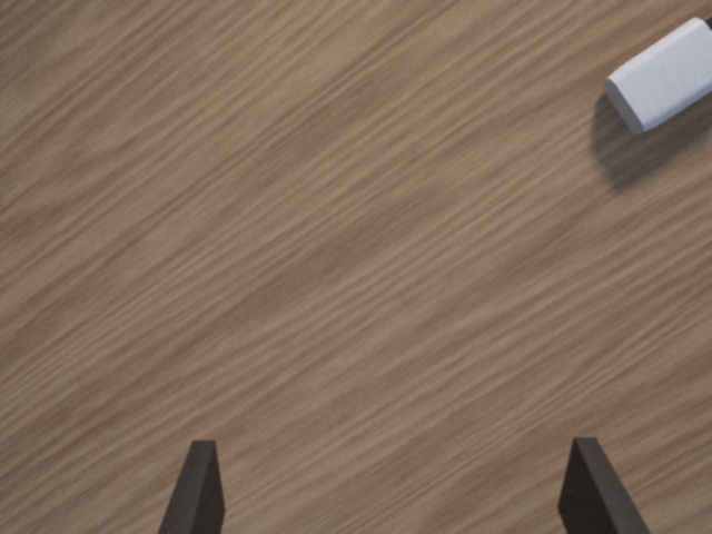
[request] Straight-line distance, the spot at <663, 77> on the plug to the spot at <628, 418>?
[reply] The straight-line distance between the spot at <663, 77> on the plug and the spot at <628, 418> is 131 mm.
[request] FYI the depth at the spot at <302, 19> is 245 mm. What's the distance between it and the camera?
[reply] The spot at <302, 19> is at a depth of 245 mm.
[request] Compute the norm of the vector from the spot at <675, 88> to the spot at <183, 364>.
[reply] The Euclidean distance from the spot at <675, 88> to the spot at <183, 364> measures 224 mm.
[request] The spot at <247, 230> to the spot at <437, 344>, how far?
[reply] The Euclidean distance from the spot at <247, 230> to the spot at <437, 344> measures 93 mm.
